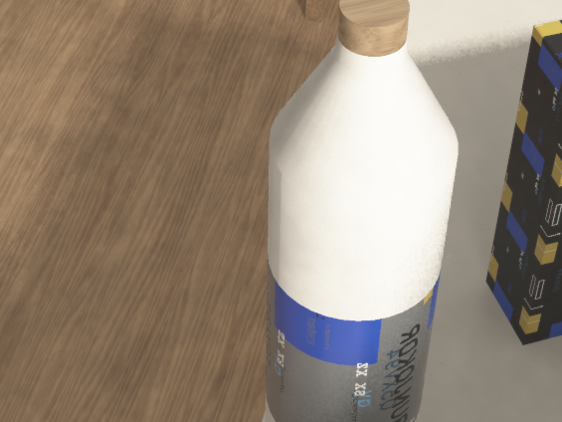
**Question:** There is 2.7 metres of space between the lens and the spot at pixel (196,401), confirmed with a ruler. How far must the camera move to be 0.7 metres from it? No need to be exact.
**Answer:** Going by the figure you gave, it's 2 metres.

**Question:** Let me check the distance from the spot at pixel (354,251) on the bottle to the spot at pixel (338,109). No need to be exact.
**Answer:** I get 0.1 metres.

